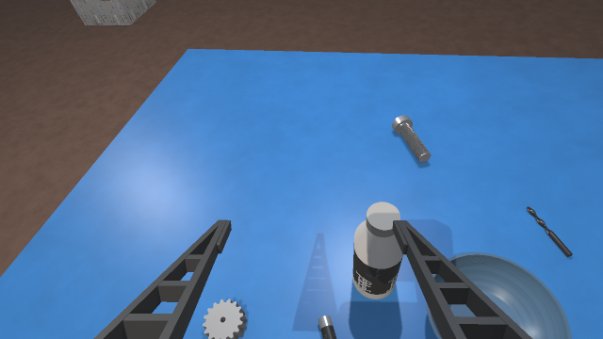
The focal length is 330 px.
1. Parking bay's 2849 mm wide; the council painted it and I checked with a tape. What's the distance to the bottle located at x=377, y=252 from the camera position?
Approximately 312 mm
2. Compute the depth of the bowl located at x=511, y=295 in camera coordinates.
Approximately 367 mm
